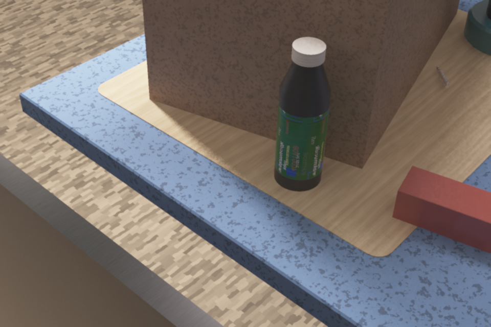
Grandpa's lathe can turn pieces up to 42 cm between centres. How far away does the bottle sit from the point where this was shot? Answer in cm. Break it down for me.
Real span ≈ 4.7 cm
Edges: (278, 112), (328, 116)
Apparent span = √((328 − 278)² + (116 − 112)²) = 50 px
Focal length ≈ 740 px
Distance from the camera = focal length × real span / apparent span = 740 × 4.7 / 50 = 69.6 cm
